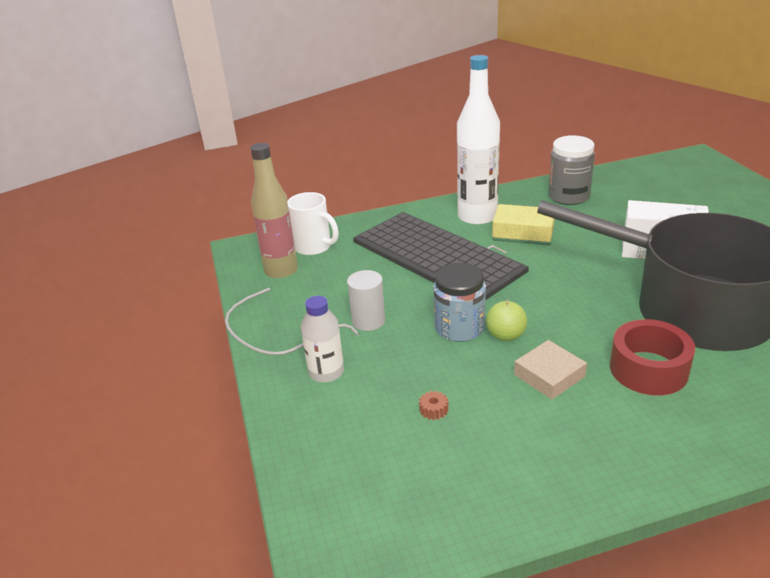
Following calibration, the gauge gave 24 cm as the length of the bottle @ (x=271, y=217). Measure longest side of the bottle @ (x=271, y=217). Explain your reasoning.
Actual size ≈ 24.0 cm (as stated)
So the length is 24.0 cm.
